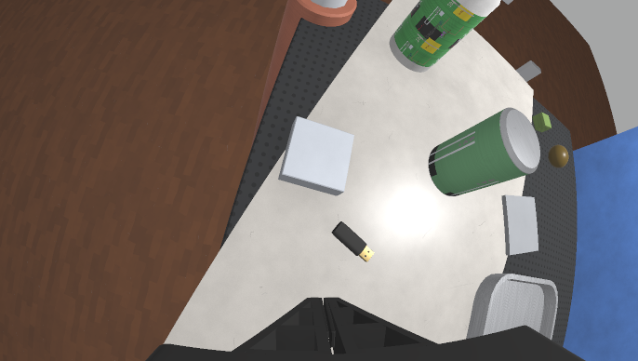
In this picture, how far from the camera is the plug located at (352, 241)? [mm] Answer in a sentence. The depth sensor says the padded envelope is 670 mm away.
I'd say 275 mm.

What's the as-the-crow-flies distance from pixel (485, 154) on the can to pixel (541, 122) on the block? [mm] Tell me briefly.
Looks like 322 mm.

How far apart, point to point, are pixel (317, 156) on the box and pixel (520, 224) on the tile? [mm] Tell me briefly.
Around 321 mm.

